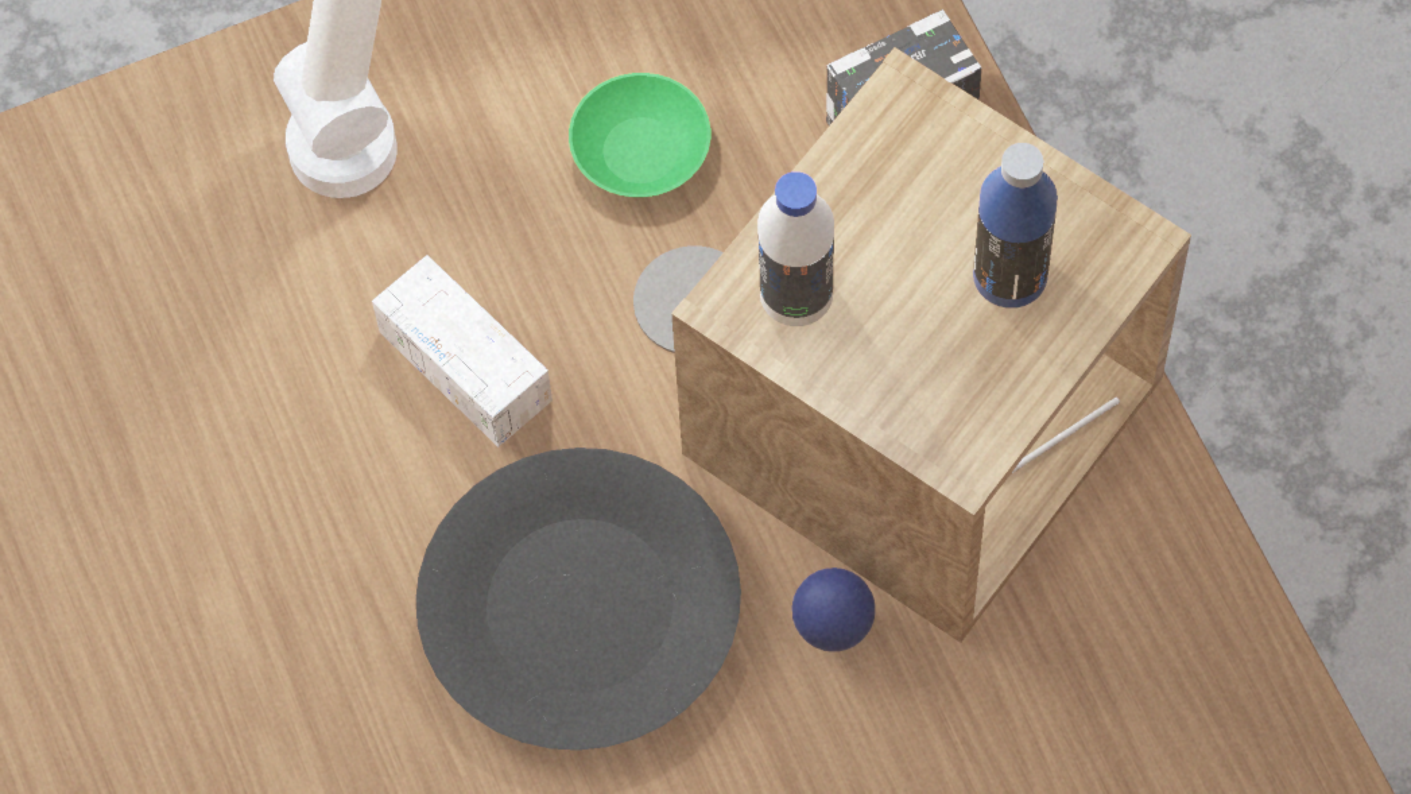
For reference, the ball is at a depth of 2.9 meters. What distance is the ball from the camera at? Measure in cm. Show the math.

Distance from the camera = 290.0 cm (as stated)
There's nothing to calculate: the depth is 290.0 cm.
